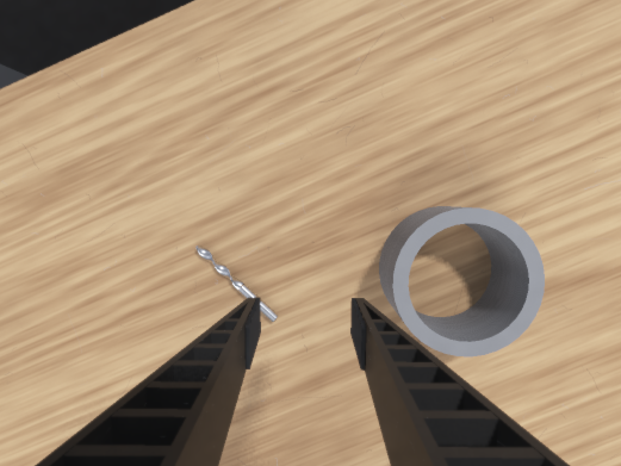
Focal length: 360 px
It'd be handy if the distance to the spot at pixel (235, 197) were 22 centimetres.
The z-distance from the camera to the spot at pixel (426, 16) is 26 centimetres.
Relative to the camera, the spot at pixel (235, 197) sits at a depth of 27.4 centimetres.
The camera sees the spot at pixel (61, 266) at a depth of 27.9 centimetres.
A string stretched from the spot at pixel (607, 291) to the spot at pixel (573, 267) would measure 3.2 centimetres.
